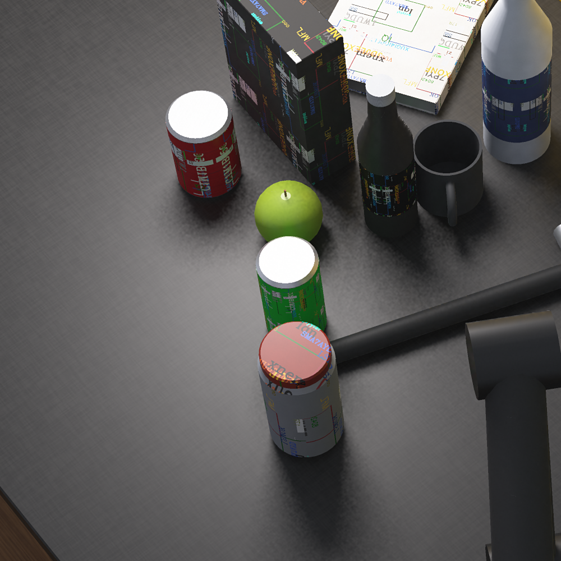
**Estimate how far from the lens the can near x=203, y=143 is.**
237 cm

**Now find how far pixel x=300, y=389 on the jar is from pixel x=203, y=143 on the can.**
36 cm

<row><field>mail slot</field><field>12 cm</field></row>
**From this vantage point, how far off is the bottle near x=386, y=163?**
229 cm

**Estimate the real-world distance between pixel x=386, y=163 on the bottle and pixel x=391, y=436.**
29 cm

